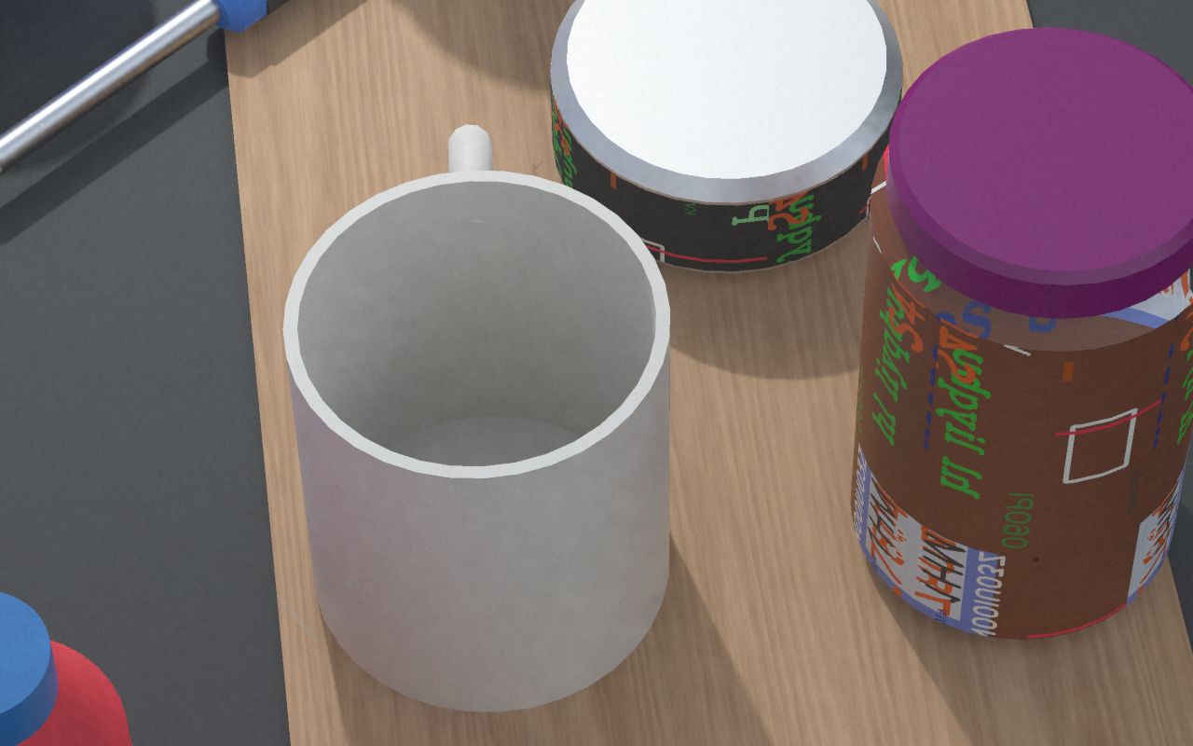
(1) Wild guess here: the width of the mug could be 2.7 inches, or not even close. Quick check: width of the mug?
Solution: 3.1 inches
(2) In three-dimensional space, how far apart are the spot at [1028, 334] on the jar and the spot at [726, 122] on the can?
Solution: 6.3 inches
